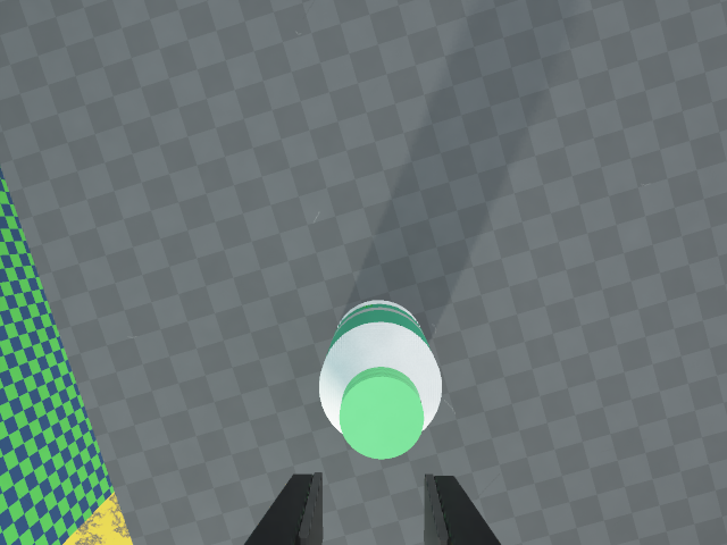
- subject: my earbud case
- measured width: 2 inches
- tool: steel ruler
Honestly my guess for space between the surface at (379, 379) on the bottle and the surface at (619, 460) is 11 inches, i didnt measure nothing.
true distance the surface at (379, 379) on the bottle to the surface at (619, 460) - 8 inches
